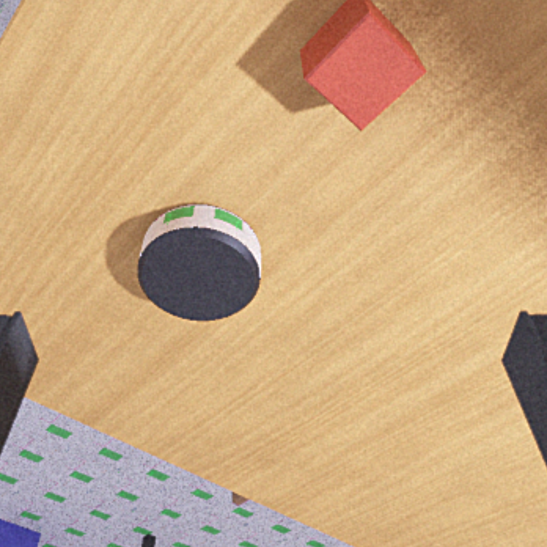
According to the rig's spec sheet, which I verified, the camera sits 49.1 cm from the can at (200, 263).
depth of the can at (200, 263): 49.1 cm
